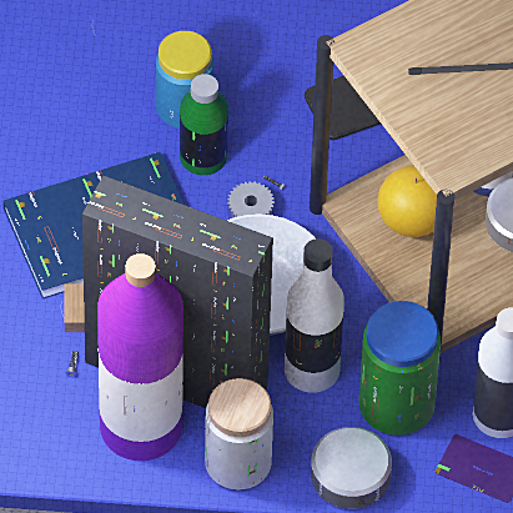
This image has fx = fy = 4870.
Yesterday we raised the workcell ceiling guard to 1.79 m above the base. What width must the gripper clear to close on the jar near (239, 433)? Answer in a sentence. I'd put it at 0.07 m.
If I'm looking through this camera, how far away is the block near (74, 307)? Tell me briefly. Approximately 5.25 m.
